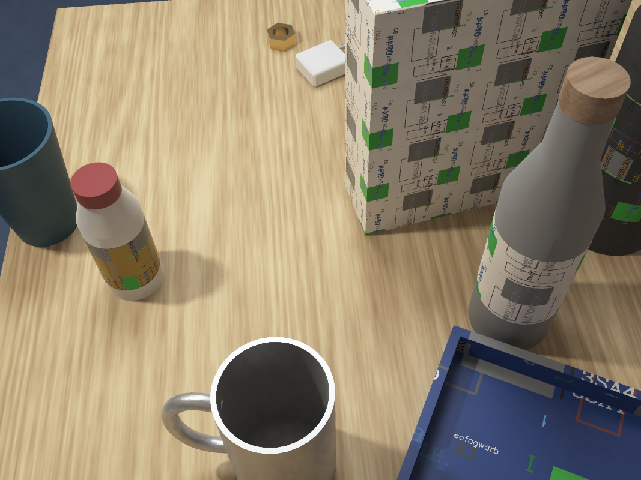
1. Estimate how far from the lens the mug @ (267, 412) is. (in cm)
47.4
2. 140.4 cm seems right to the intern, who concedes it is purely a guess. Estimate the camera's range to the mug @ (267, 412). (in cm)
47.4
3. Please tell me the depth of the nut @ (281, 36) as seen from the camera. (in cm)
72.9
